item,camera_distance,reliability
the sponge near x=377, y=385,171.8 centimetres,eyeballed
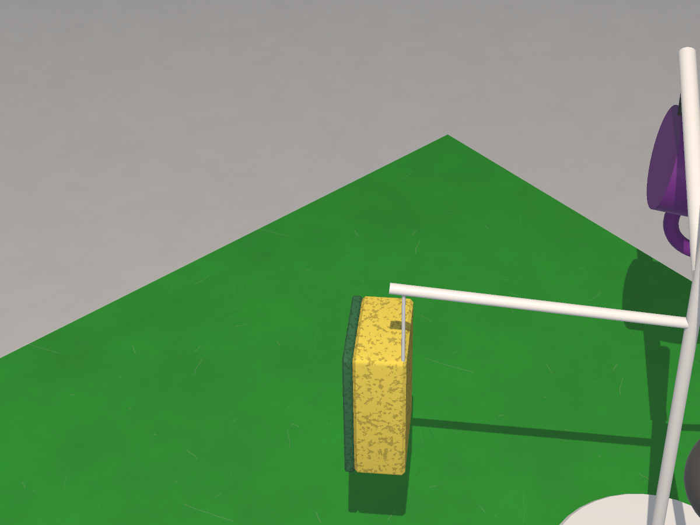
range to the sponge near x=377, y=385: 85.2 centimetres
